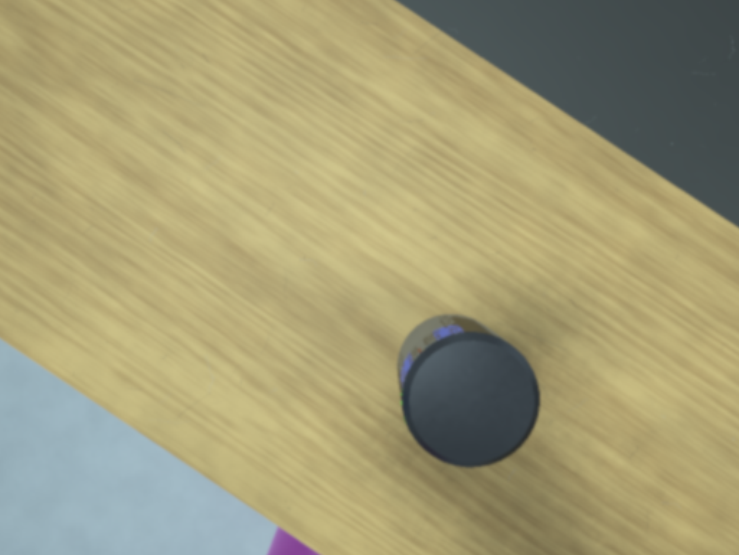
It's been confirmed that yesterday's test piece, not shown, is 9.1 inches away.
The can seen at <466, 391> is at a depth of 13.6 inches.
